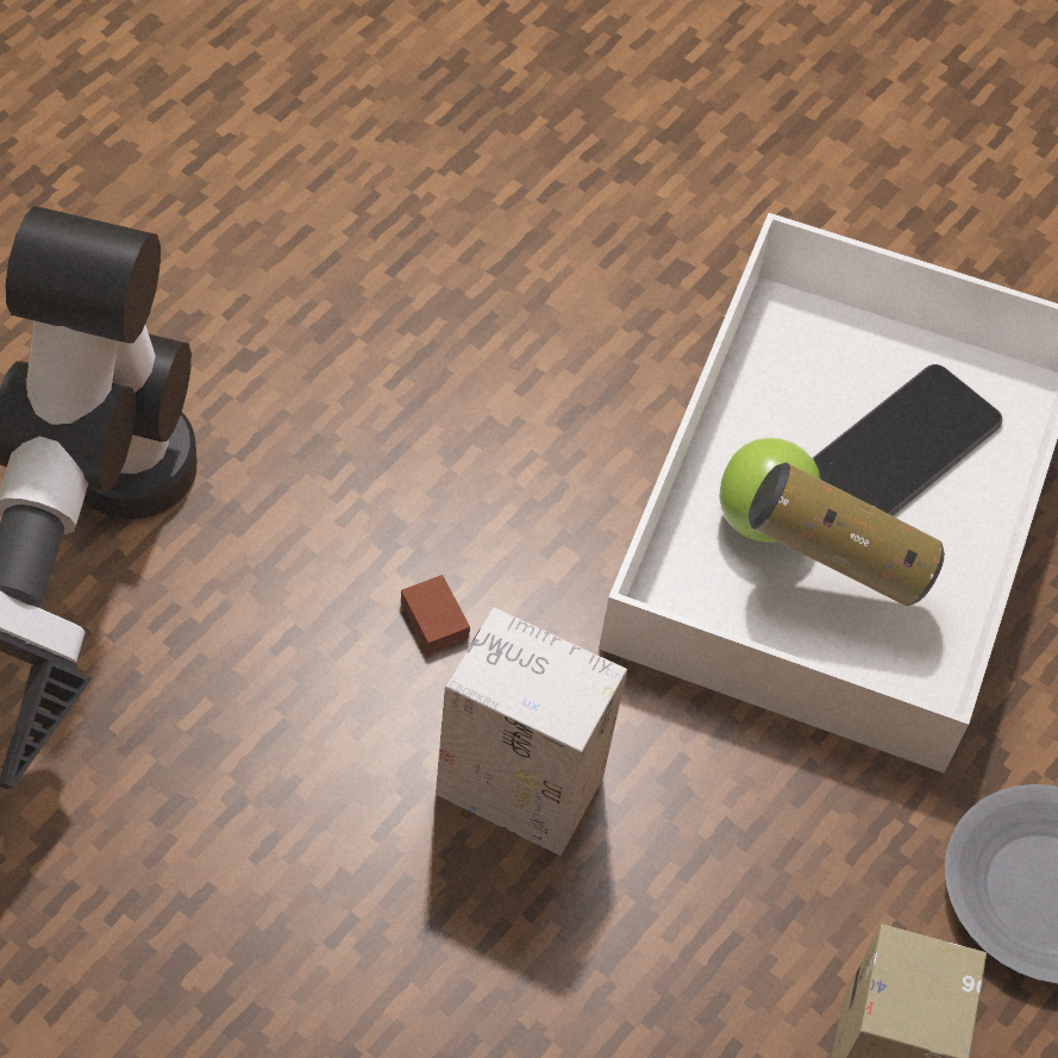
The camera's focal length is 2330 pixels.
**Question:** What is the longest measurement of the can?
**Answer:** 0.14 m

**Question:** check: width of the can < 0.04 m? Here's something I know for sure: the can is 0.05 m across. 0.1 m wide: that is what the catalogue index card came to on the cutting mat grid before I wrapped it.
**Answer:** nope

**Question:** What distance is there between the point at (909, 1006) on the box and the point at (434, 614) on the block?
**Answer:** 0.44 m

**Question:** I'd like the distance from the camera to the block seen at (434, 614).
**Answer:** 1.66 m

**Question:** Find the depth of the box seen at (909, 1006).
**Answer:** 1.39 m

